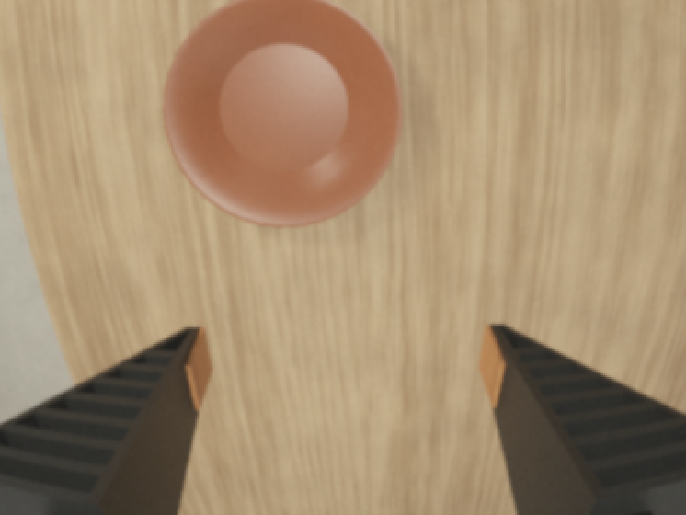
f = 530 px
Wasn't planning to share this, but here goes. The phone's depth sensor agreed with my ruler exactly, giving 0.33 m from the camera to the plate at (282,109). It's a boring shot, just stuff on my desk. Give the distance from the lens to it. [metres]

0.33 m

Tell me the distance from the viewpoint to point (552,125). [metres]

Around 0.338 m

